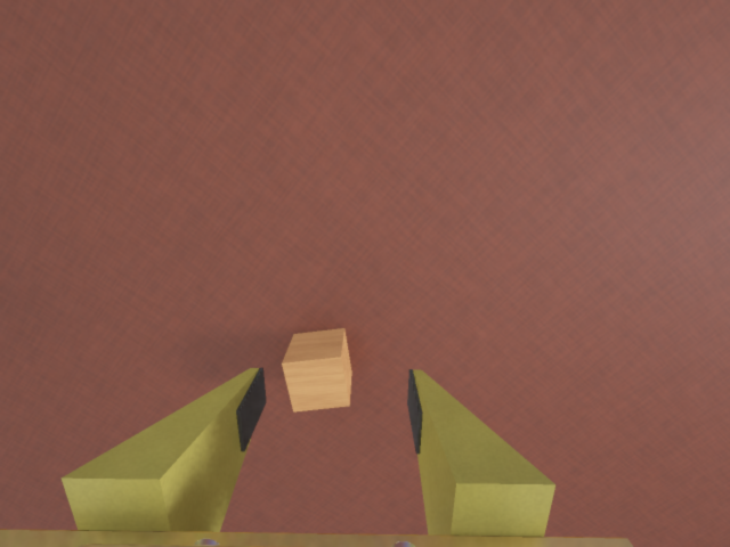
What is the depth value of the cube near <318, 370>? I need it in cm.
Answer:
17.4 centimetres
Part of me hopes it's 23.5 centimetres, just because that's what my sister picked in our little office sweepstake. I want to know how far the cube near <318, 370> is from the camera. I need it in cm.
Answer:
17.4 centimetres
